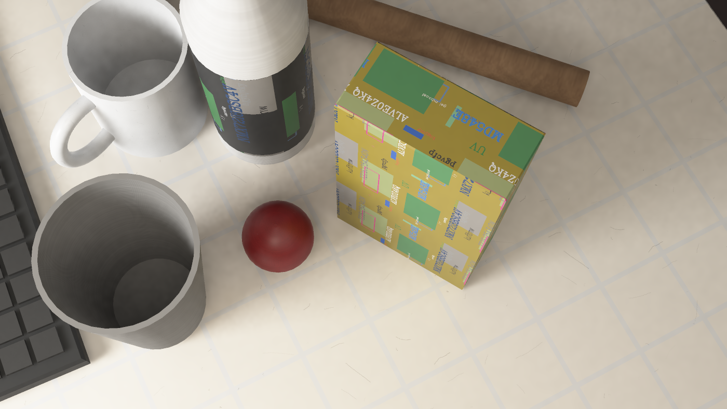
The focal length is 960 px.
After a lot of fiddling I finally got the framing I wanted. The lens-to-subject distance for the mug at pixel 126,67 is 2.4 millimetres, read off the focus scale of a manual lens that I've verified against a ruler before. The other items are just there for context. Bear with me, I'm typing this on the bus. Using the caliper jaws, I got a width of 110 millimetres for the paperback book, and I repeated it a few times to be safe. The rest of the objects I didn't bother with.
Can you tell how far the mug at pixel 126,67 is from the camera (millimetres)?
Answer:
I think there's been a mix-up: it looks like 634 millimetres, not 2.4 millimetres.
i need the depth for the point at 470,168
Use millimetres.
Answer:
Roughly 436 millimetres
